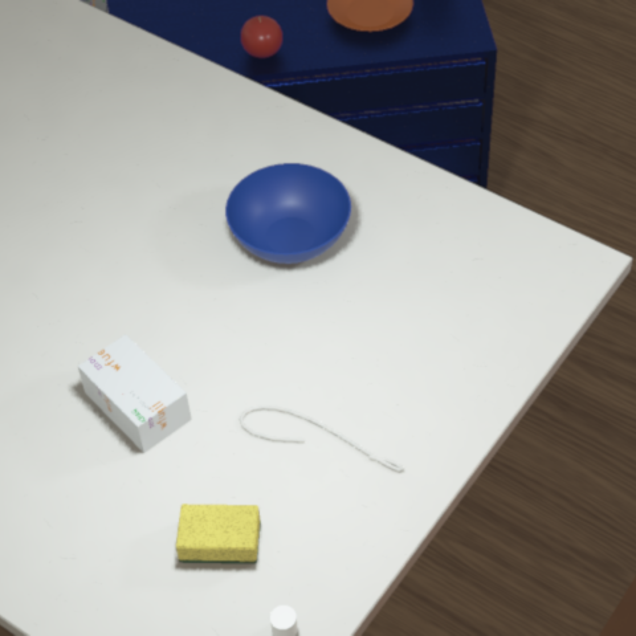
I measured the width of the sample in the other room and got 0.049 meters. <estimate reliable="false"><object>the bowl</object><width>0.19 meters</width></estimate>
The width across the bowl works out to 0.17 meters.
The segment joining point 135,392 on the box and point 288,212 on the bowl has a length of 0.39 meters.
